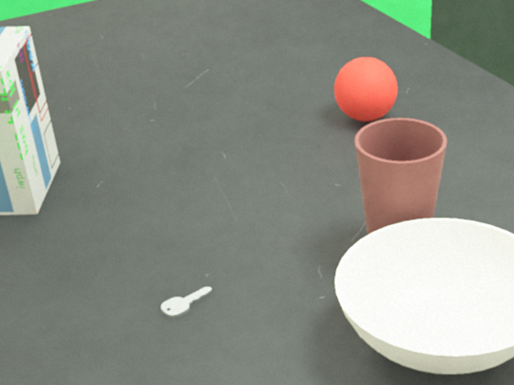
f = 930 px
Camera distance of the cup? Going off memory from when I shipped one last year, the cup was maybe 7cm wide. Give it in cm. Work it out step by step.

Real span ≈ 6.8 cm
Edge pixels: (360, 179), (440, 168)
Apparent span = √((440 − 360)² + (179 − 168)²) = 81 px
Distance = focal length × real span / apparent span = 930 × 6.8 / 81 = 78.1 cm
